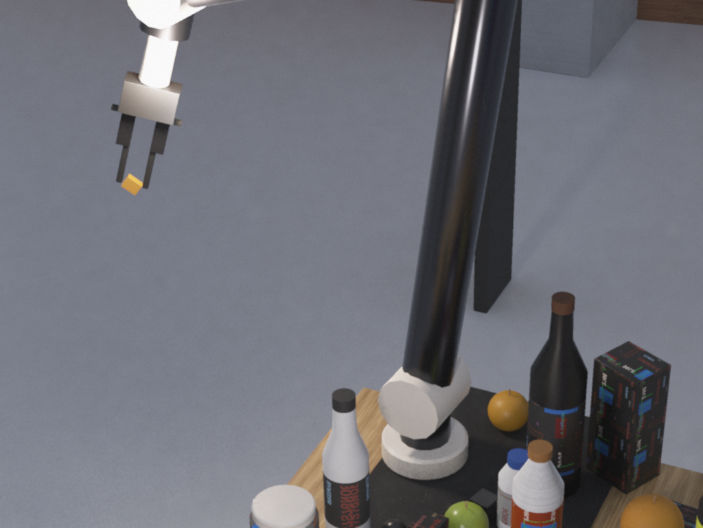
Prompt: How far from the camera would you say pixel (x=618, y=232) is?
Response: 3.86 m

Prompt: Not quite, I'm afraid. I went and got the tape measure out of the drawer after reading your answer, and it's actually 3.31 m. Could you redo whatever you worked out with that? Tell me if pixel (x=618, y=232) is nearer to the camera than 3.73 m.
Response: yes

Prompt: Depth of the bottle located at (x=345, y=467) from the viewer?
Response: 1.58 m

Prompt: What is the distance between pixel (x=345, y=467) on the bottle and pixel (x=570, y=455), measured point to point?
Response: 0.28 m

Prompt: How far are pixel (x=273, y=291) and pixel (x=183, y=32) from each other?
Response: 1.43 m

